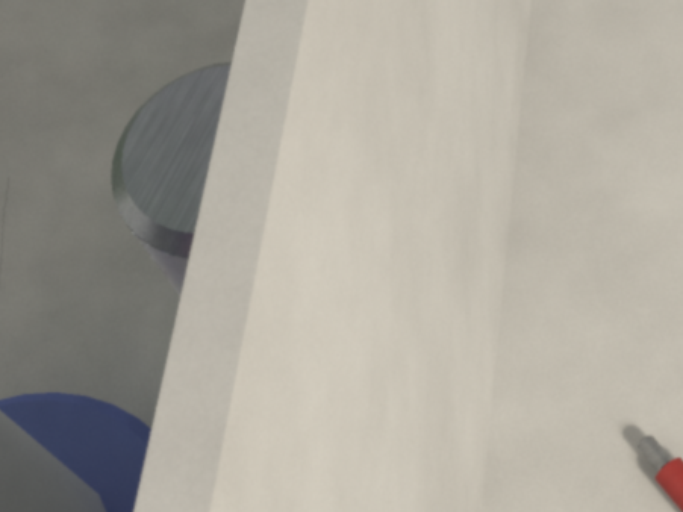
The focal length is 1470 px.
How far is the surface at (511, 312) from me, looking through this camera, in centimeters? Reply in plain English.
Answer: Relative to the camera, the surface at (511, 312) sits at a depth of 45.1 centimetres.
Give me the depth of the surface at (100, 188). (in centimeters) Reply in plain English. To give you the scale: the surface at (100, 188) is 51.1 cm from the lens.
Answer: The distance between the lens and the surface at (100, 188) is 51.1 centimetres.
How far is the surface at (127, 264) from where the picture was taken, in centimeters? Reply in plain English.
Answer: The surface at (127, 264) sits 49.5 centimetres from the camera.
